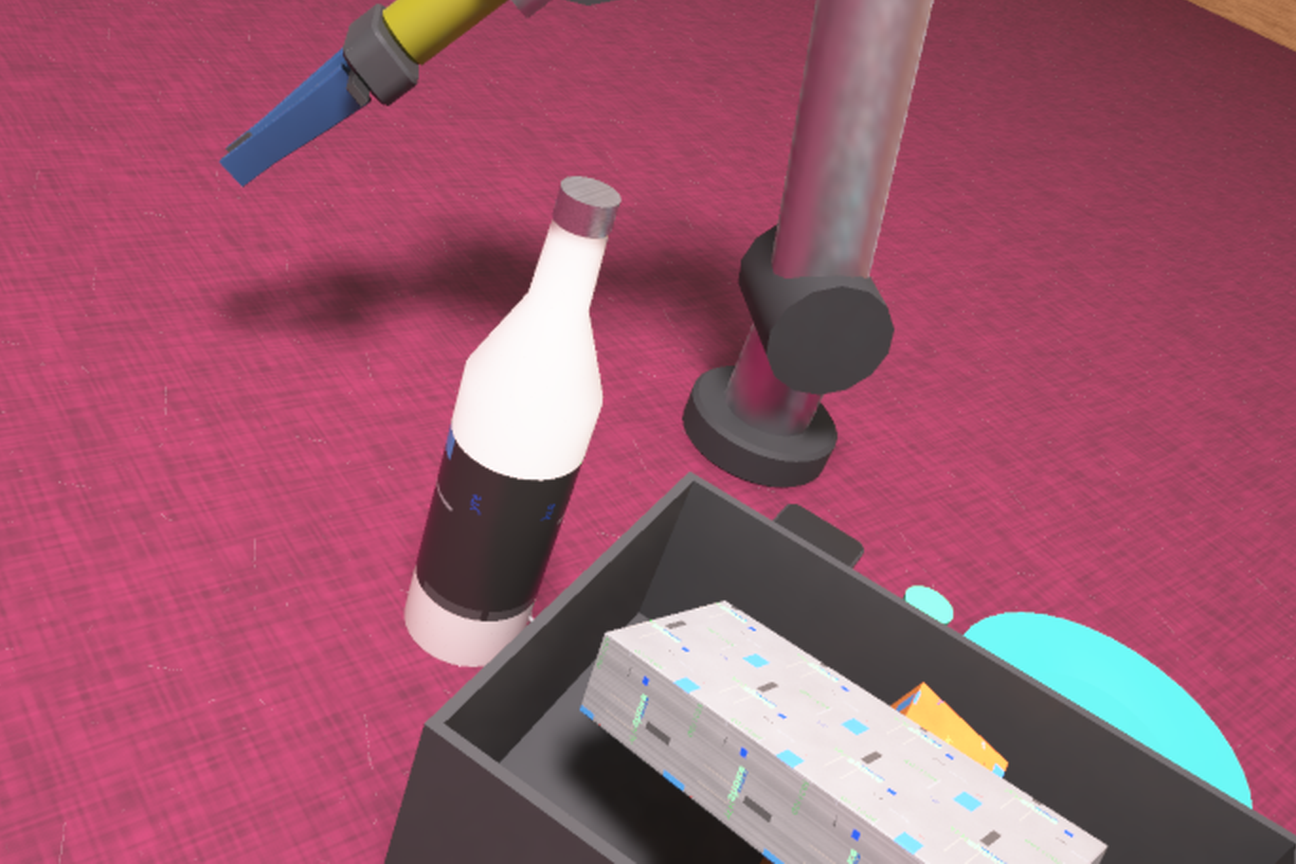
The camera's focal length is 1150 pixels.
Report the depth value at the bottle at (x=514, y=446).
60 cm

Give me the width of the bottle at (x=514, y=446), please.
7 cm

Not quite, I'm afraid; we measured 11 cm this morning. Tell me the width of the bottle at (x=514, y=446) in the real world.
11 cm

